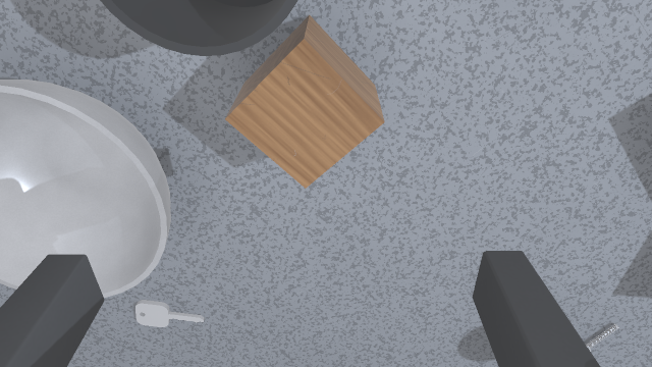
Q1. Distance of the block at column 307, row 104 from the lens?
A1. The z-distance from the camera to the block at column 307, row 104 is 18 cm.

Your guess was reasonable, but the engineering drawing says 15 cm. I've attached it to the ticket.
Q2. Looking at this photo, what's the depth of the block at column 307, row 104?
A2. Along the camera's viewing axis, the block at column 307, row 104 is 15 cm out.

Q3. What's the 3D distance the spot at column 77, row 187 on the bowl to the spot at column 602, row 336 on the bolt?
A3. The distance from the spot at column 77, row 187 on the bowl to the spot at column 602, row 336 on the bolt is 31 cm.

